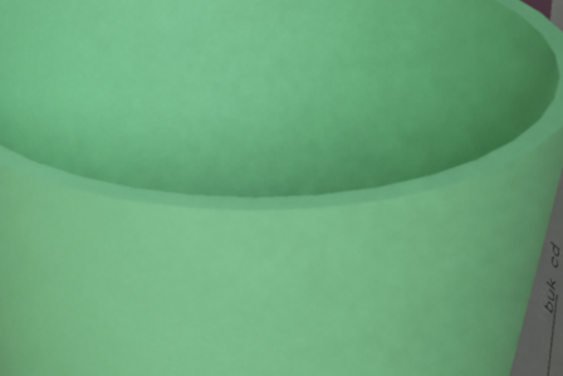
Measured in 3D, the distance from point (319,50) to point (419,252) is 7.4 centimeters.
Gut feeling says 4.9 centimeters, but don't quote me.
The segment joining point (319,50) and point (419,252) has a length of 7.4 centimeters.
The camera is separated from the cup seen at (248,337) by 20 centimeters.
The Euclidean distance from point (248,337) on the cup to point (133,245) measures 1.7 centimeters.
